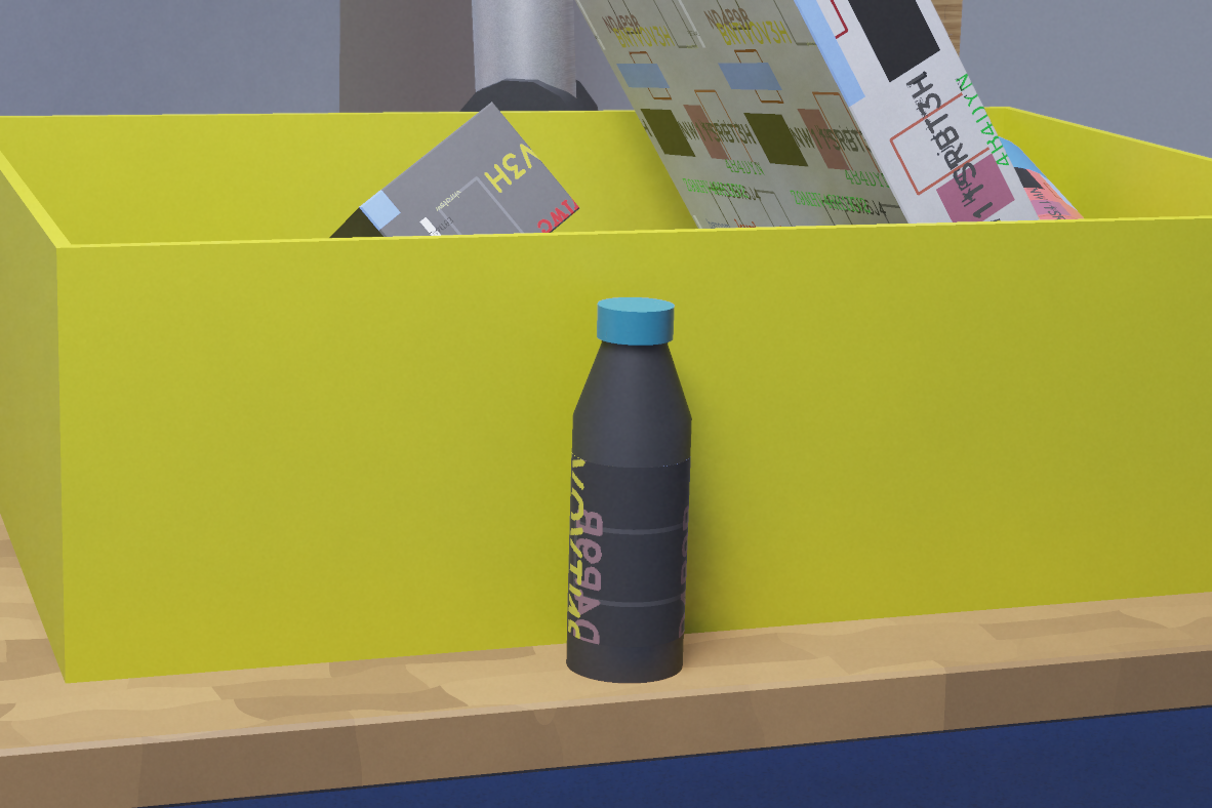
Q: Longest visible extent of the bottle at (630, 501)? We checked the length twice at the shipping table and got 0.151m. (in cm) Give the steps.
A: Physical size = 15.1 cm, as given
There's nothing to calculate: the length is 15.1 cm.
